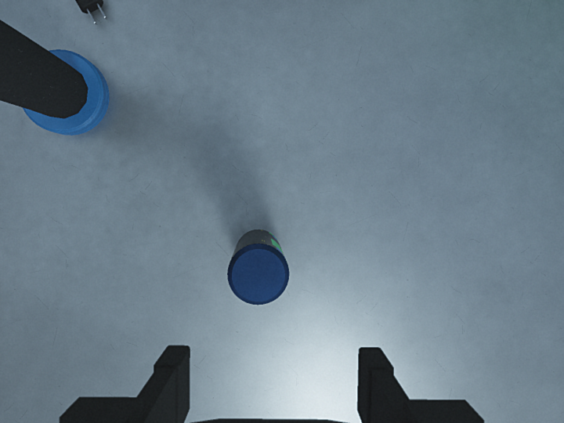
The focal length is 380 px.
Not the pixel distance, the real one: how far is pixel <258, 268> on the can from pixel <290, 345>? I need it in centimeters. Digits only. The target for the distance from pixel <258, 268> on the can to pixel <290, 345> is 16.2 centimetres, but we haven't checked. 18.5
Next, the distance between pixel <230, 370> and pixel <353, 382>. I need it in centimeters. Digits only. 15.2
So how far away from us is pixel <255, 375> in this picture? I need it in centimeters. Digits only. 46.4
